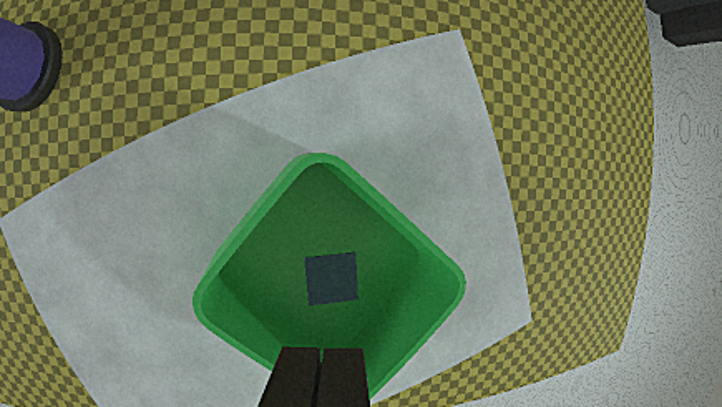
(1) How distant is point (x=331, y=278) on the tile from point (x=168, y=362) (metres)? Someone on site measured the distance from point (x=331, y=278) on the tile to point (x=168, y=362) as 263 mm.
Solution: 0.263
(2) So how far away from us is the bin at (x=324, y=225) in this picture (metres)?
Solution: 0.439
